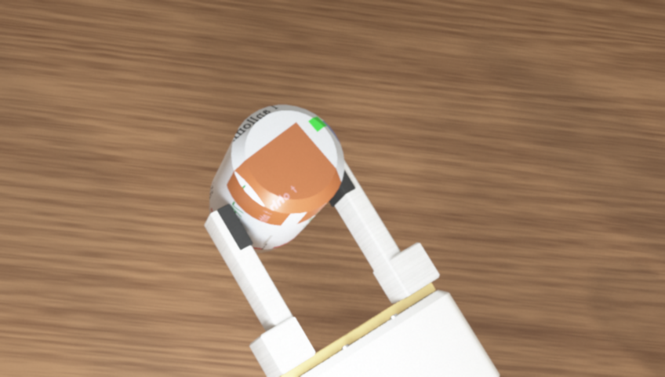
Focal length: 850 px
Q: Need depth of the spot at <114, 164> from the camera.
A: The spot at <114, 164> has a depth from the camera of 71.5cm.
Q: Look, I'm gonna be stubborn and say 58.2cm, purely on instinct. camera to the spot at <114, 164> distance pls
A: Seen from the camera, the spot at <114, 164> lies at a depth of 71.5cm.
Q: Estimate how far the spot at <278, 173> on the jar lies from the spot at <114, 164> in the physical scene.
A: As the crow flies, the spot at <278, 173> on the jar to the spot at <114, 164> is 31.4cm.
